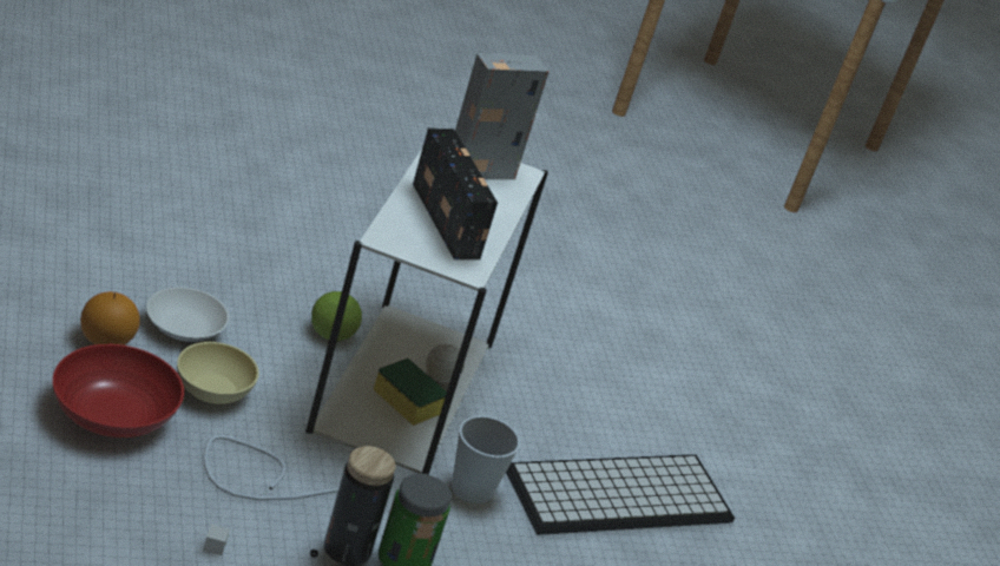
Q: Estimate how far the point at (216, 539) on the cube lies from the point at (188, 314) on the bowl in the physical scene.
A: About 0.47 m.
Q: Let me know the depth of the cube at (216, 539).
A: About 2.15 m.
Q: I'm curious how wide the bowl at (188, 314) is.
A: About 0.11 m.
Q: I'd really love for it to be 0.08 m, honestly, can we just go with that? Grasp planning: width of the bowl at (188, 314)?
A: About 0.11 m.
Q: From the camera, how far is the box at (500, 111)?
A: About 2.37 m.
